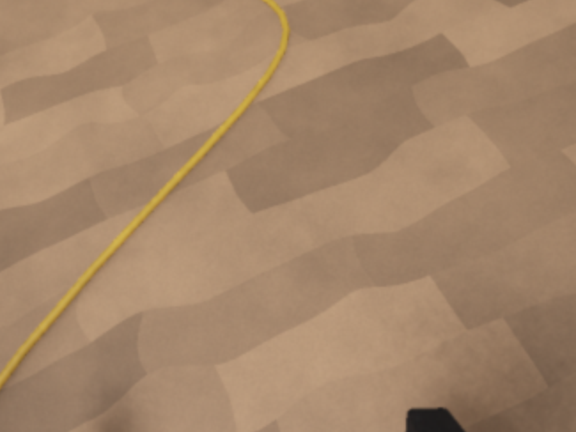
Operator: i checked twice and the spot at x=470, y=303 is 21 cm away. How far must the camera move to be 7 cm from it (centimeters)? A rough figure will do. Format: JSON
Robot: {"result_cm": 14}
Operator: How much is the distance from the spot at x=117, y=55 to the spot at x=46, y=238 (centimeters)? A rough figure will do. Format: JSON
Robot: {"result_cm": 10}
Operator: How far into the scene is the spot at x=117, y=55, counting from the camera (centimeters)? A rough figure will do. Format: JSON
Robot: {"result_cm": 29}
